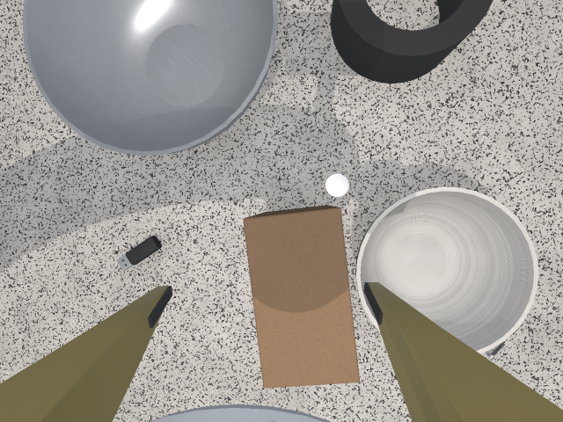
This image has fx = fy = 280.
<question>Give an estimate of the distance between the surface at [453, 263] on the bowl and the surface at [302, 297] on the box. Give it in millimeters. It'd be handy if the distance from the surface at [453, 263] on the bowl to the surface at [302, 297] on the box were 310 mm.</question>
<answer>161</answer>
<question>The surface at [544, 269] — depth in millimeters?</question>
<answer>246</answer>
